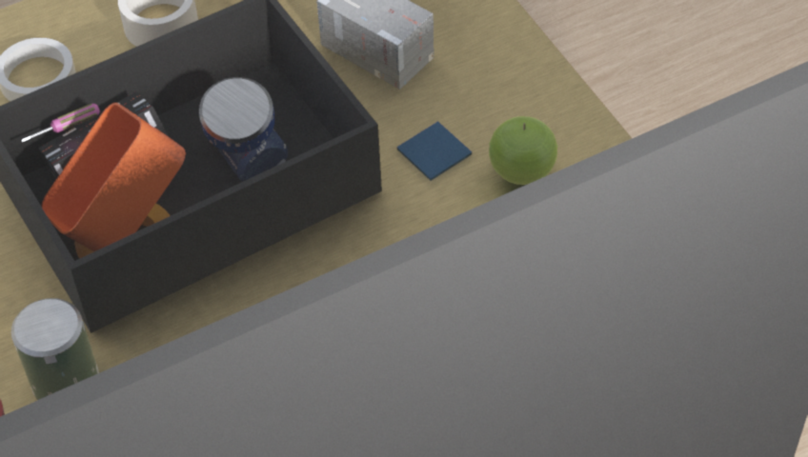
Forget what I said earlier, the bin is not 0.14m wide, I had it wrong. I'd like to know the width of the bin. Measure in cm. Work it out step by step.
Distance ≈ 177.8 cm
Edge pixels: (72, 239), (151, 125)
Span in pixels = √((151 - 72)² + (239 - 125)²) = 139 px
Focal length ≈ 1640 px
Real span = distance · span in pixels / focal length = 177.8 · 139 / 1640 = 15.1 cm
